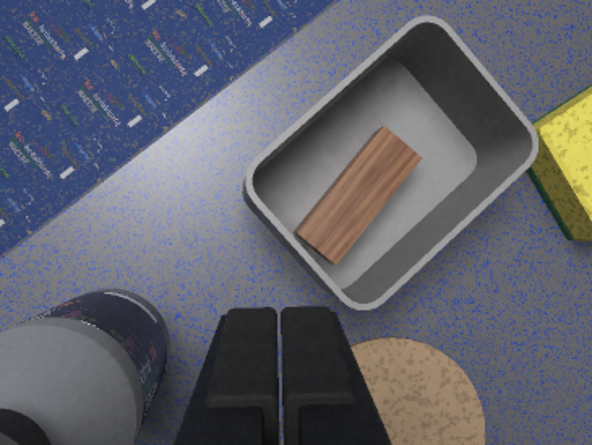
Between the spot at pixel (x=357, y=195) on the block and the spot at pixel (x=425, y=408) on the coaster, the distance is 0.12 m.
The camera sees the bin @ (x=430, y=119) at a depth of 0.29 m.
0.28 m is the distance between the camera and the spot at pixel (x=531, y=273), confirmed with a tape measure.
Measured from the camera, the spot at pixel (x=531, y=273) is 0.28 m away.
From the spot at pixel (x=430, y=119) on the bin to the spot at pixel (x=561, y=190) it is 0.07 m.
